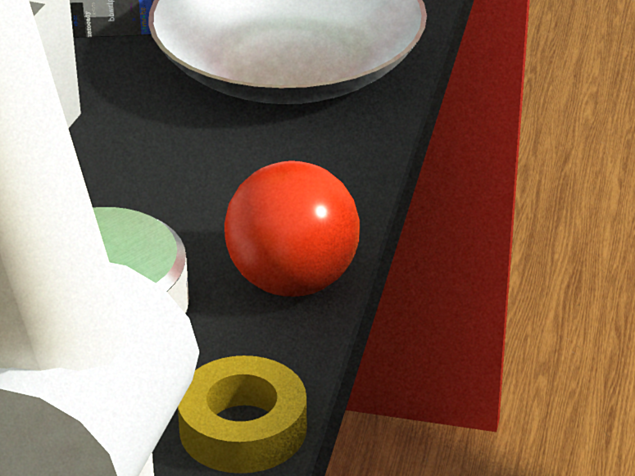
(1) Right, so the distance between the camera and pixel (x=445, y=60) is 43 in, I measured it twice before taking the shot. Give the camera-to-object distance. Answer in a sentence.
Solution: The depth at pixel (x=445, y=60) is 43 in.
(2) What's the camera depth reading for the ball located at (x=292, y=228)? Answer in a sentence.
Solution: The depth at the ball located at (x=292, y=228) is 34 in.
